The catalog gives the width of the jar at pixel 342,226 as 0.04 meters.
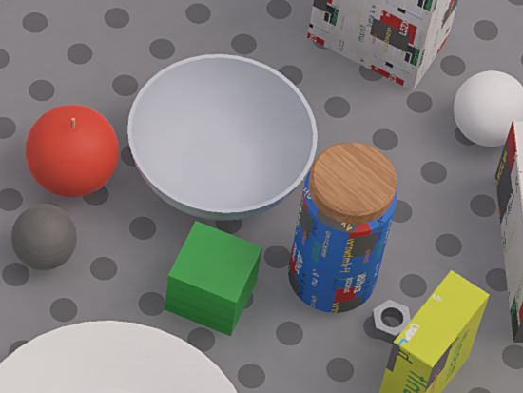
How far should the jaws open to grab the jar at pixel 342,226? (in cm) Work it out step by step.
Actual span = 4.0 cm (given)
No estimate is needed, so the answer is 4.0 cm.
